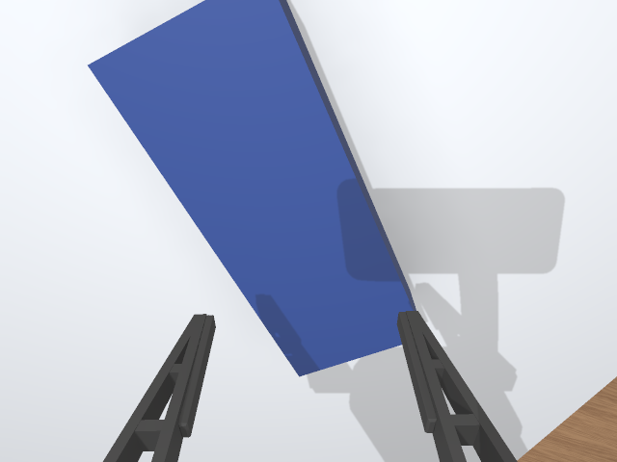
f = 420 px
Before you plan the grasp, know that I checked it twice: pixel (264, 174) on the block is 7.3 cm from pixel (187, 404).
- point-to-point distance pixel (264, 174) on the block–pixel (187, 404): 7.3 cm
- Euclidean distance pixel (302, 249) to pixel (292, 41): 6.9 cm
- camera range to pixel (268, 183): 14 cm
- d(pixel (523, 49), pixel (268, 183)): 10 cm
